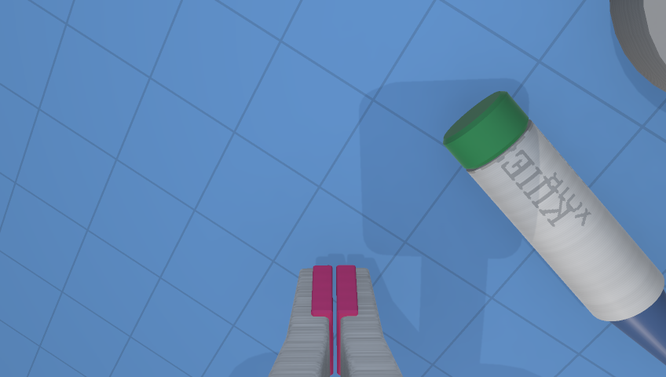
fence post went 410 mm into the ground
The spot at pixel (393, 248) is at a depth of 135 mm.
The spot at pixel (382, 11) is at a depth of 117 mm.
